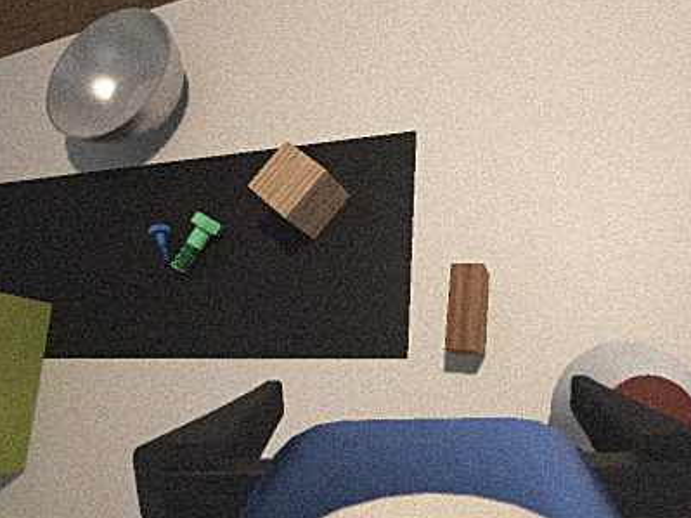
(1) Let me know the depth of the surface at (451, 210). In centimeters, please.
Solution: 40.1 centimeters
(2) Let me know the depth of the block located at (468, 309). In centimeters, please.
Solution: 33.6 centimeters
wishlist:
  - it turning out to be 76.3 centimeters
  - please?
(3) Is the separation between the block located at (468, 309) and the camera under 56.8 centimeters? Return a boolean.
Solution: true
